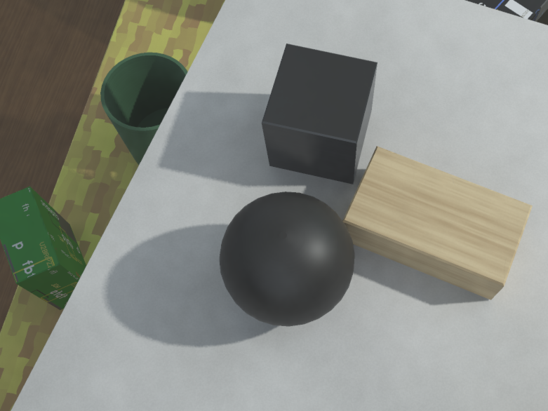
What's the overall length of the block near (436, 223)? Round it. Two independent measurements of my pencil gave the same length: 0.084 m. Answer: approx. 0.07 m
